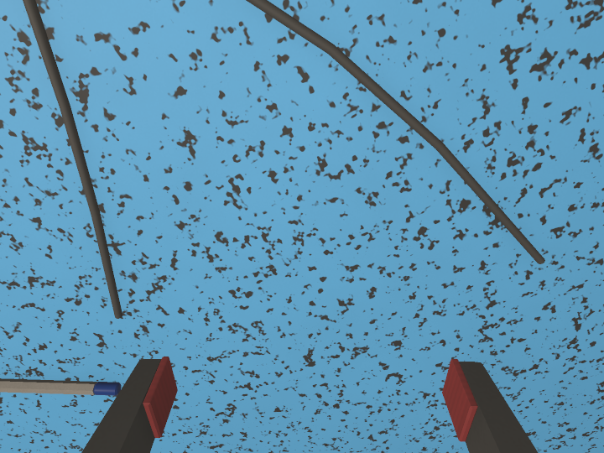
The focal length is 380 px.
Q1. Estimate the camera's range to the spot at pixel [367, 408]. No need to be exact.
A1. about 10 in

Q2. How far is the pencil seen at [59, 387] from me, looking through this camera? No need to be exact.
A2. about 9 in

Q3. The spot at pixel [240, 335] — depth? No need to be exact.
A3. about 8 in

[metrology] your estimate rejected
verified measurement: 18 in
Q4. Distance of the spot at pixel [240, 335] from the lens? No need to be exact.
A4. 18 in

